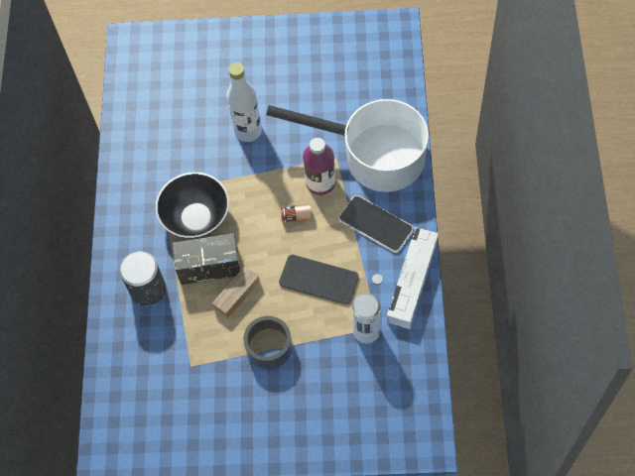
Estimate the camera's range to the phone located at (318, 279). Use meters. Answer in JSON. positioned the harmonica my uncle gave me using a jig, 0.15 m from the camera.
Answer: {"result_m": 2.24}
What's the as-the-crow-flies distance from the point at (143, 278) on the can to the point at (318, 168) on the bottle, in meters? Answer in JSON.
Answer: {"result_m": 0.41}
